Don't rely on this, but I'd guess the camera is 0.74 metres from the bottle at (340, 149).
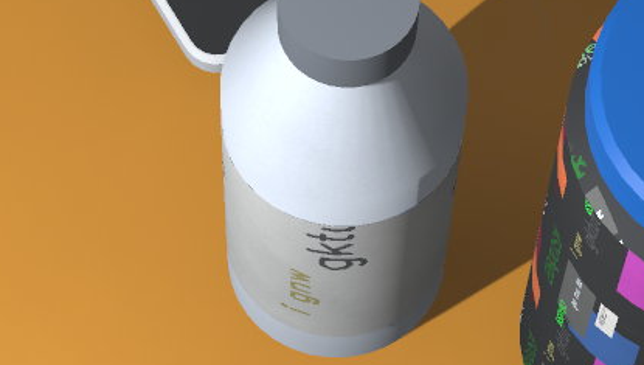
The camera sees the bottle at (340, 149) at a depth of 0.604 metres.
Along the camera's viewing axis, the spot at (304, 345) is 0.699 metres out.
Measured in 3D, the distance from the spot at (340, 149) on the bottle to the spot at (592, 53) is 0.058 metres.
